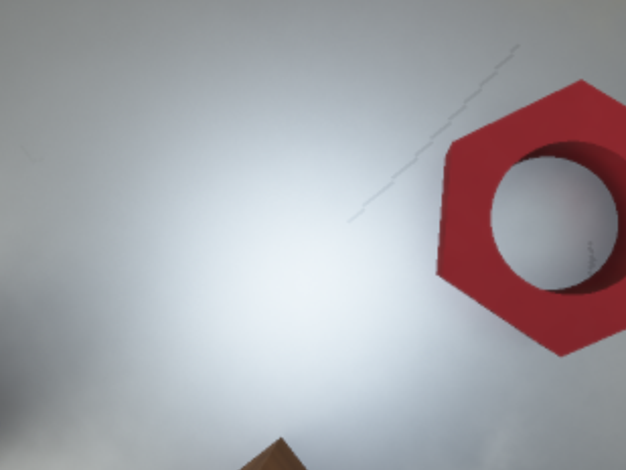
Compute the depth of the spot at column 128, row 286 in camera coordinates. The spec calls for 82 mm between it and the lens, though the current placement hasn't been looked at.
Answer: 157 mm
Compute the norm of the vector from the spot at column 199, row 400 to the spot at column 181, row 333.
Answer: 14 mm
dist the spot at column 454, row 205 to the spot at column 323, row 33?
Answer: 47 mm
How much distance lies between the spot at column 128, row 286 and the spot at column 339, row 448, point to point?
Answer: 52 mm
